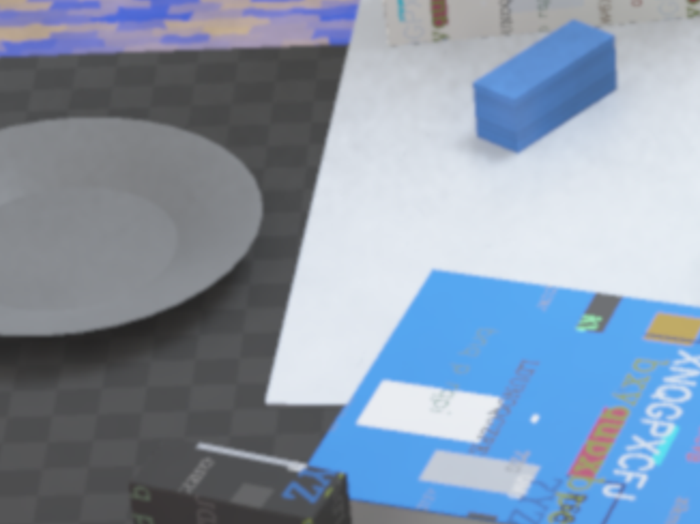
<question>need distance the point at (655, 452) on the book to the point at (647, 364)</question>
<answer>~6 cm</answer>
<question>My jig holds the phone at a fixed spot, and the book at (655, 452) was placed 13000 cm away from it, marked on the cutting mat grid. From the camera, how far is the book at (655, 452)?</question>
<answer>It looks closer to 175 cm, so I'd double-check that 13000 cm.</answer>
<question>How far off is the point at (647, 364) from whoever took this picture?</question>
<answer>~180 cm</answer>
